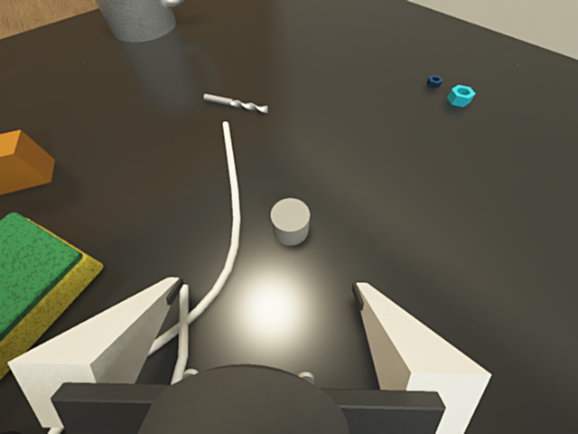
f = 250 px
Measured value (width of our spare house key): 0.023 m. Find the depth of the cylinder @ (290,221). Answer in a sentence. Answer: Measured from the camera, the cylinder @ (290,221) is 0.171 m away.
